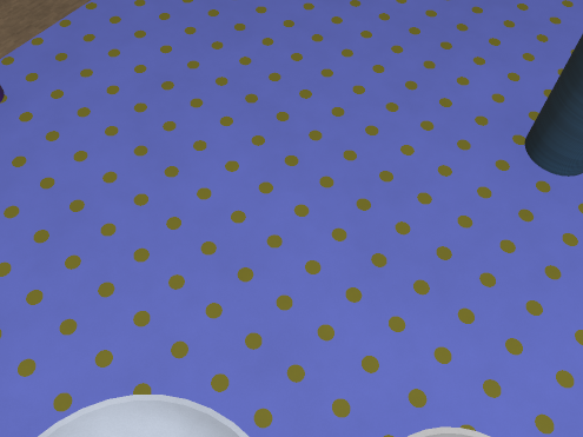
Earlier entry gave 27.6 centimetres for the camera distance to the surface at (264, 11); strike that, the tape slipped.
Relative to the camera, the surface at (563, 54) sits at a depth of 46 centimetres.
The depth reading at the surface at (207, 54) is 43.2 centimetres.
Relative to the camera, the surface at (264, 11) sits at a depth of 46.8 centimetres.
